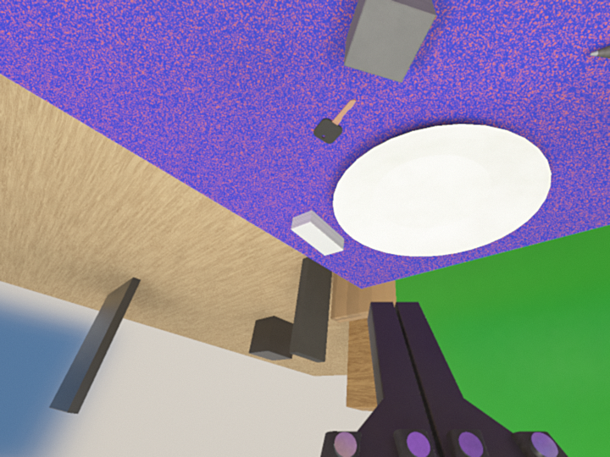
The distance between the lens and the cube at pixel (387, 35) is 203mm.
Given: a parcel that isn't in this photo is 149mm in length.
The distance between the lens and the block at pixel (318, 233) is 448mm.
